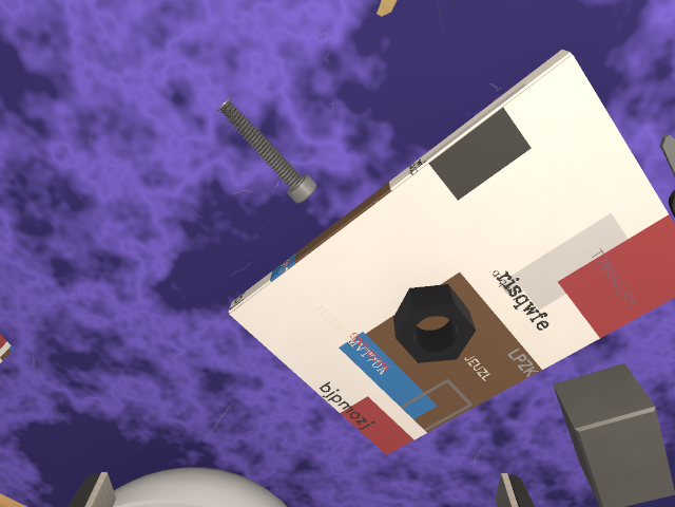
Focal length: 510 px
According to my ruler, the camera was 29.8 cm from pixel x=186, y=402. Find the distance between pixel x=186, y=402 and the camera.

29.8 cm

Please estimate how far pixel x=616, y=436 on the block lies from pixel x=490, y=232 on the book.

about 12.4 cm

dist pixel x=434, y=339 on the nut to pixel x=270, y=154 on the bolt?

about 11.8 cm

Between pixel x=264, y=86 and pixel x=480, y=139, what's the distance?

about 9.3 cm

